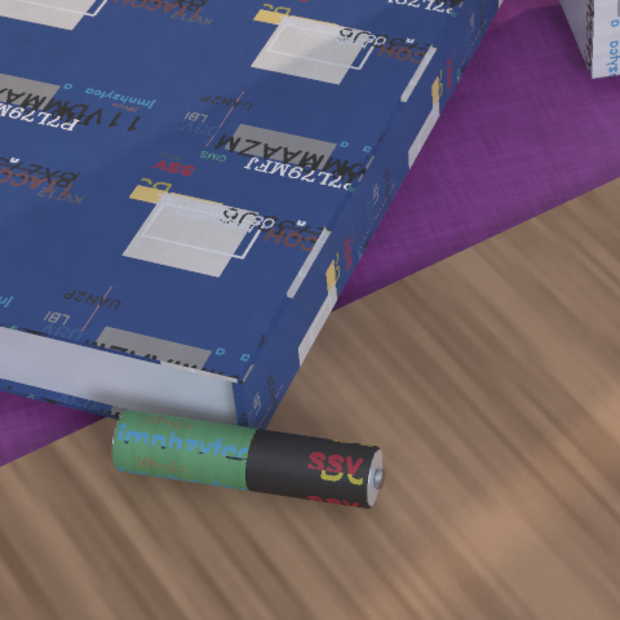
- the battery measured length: 1.8 inches
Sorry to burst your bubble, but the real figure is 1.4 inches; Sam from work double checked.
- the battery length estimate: 1.4 inches
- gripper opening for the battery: 0.3 inches
